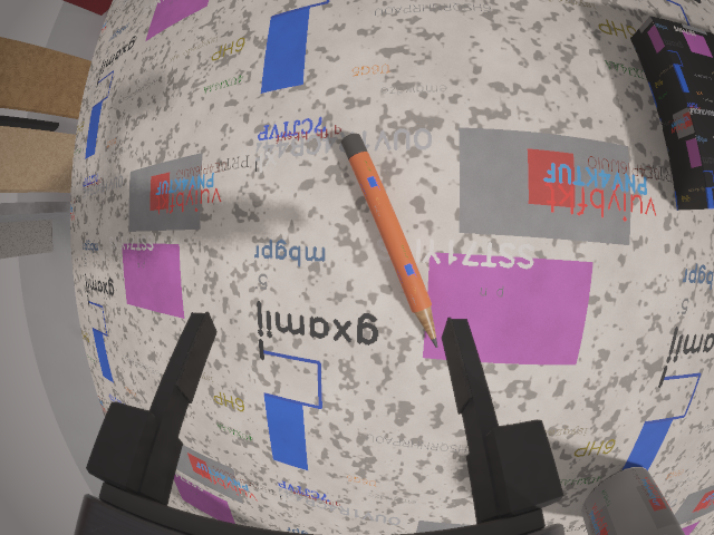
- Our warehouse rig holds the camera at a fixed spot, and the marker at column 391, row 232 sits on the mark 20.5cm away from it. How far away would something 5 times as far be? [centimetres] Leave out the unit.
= 102.5
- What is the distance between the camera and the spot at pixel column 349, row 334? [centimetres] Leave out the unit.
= 24
